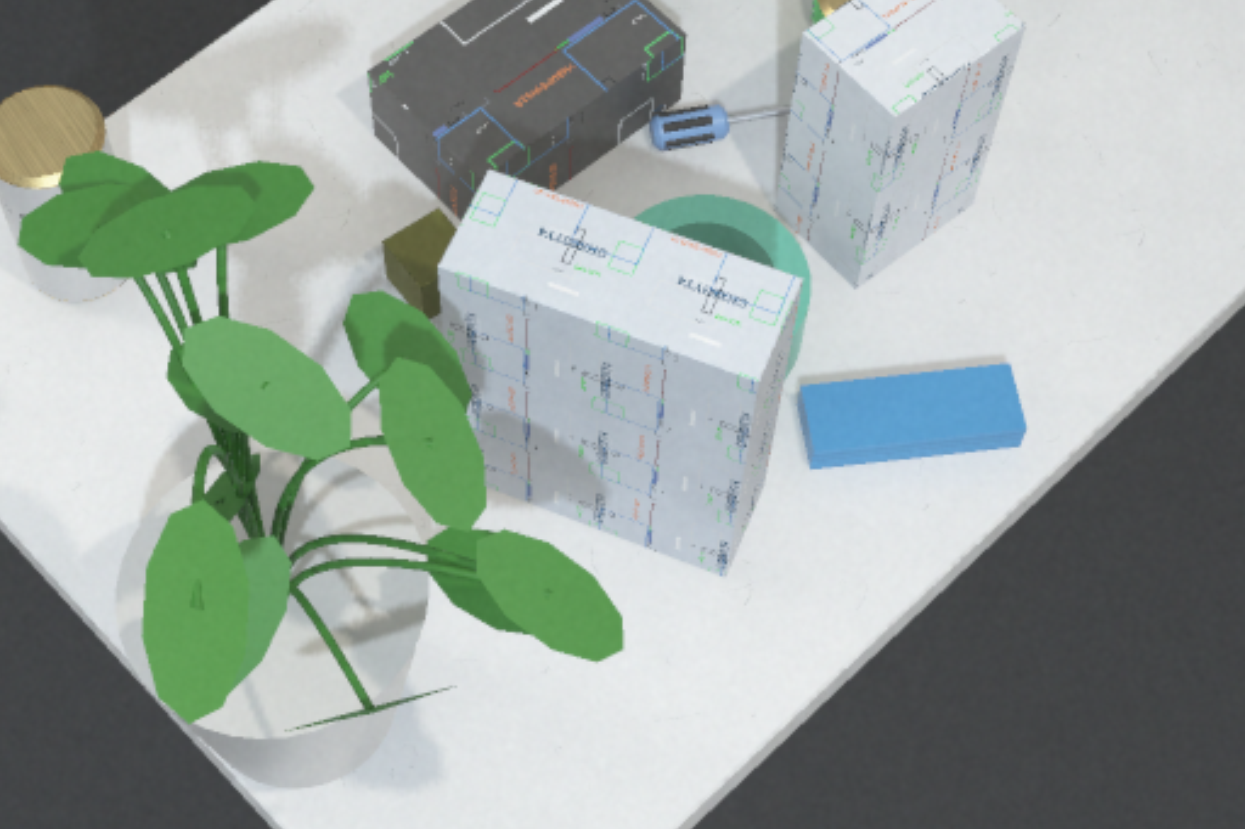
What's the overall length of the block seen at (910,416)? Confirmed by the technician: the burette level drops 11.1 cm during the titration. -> 11.8 cm
